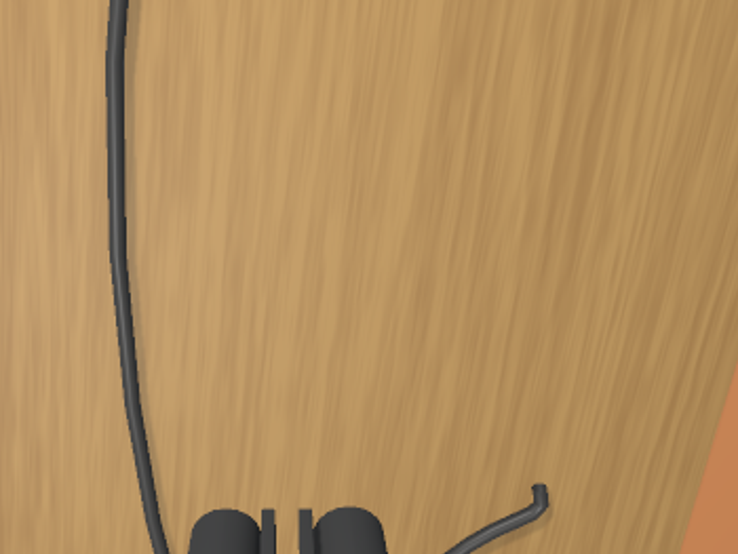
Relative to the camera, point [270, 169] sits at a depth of 22 centimetres.
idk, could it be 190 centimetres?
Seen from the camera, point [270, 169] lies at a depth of 22 centimetres.
